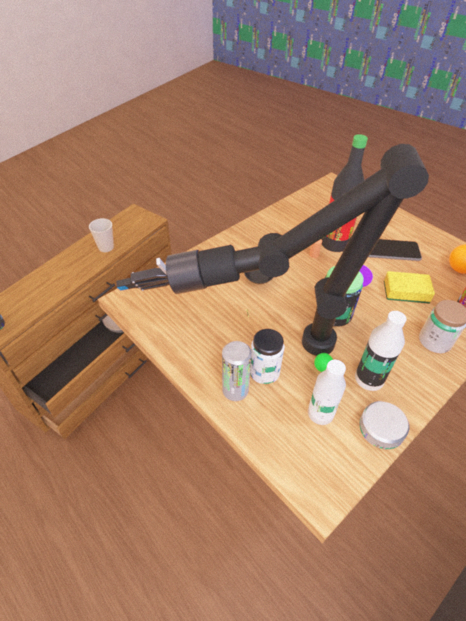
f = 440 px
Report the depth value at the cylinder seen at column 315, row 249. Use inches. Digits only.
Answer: 44.5
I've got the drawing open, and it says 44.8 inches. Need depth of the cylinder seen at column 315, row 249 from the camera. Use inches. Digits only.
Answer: 44.8
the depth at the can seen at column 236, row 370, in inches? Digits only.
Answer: 30.8
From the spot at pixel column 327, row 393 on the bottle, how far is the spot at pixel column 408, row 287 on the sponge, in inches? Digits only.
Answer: 16.9
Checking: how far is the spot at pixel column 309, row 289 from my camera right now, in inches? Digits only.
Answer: 42.6
